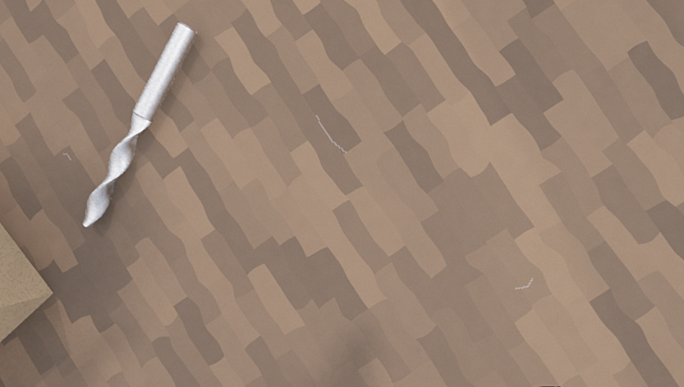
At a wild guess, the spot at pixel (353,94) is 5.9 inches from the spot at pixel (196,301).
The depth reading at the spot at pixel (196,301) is 9.1 inches.
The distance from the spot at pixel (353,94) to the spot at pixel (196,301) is 4.8 inches.
